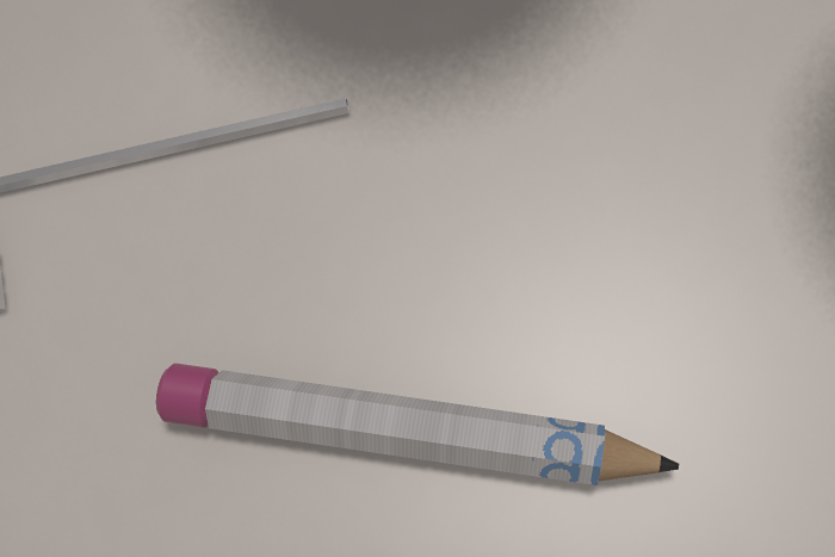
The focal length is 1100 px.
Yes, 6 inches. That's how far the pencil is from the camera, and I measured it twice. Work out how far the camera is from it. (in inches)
6 inches.
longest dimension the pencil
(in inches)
2.9 inches.
